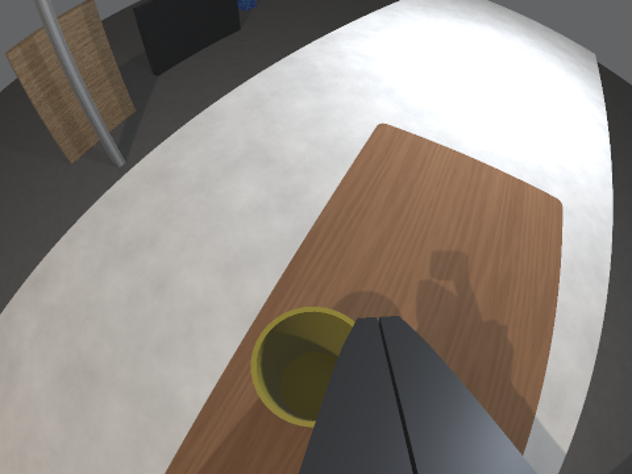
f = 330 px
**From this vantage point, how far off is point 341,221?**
34.7 centimeters.

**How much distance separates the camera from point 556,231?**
33.9 centimeters.

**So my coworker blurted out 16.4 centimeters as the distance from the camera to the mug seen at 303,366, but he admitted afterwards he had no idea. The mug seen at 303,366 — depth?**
26.6 centimeters.

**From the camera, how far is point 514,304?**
29.3 centimeters.

